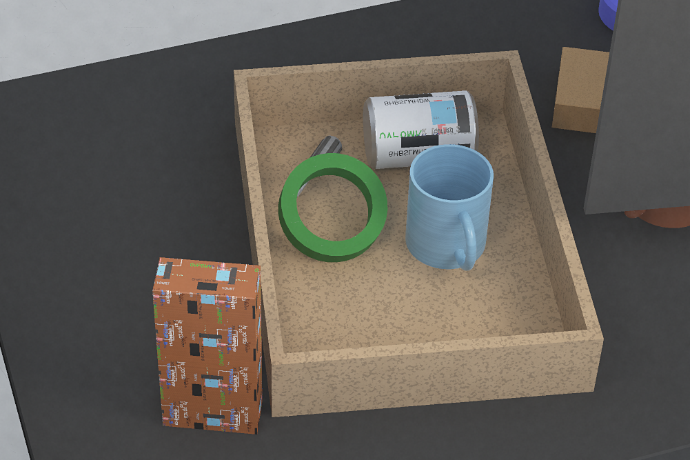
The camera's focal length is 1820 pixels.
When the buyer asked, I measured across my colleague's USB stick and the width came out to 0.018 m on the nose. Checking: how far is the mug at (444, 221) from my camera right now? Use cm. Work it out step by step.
Actual span ≈ 7.8 cm
Edge pixels: (408, 202), (488, 211)
Apparent span = √((488 − 408)² + (211 − 202)²) = 81 px
Distance = focal length × actual span ÷ apparent span = 1820 × 7.8 ÷ 81 = 175.3 cm
